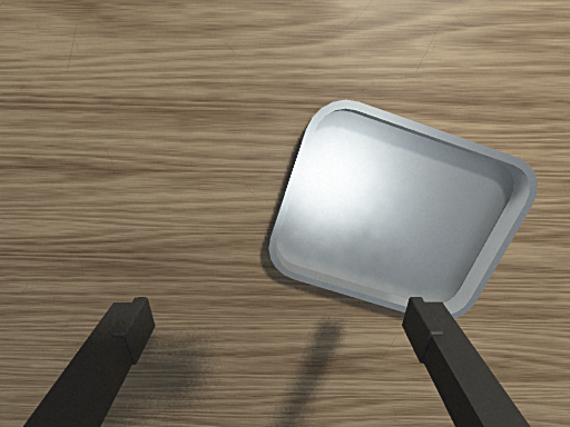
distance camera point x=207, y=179 Roughly 160 millimeters
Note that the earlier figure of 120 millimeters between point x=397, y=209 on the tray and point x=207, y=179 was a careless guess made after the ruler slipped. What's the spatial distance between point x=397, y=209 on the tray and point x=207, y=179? Roughly 110 millimeters
